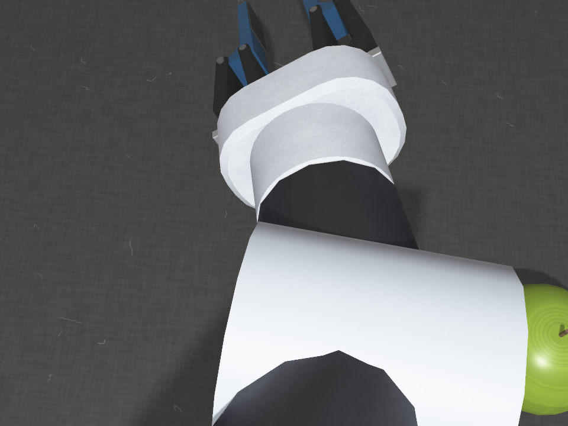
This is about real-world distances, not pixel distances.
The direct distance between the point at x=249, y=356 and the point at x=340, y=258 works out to 41mm.
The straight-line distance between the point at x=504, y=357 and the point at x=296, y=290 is 61mm.
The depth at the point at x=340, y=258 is 212mm.
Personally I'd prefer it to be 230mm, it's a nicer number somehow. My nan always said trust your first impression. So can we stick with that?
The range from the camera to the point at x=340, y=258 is 212mm.
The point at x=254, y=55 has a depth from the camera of 391mm.
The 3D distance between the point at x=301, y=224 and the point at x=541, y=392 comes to 227mm.
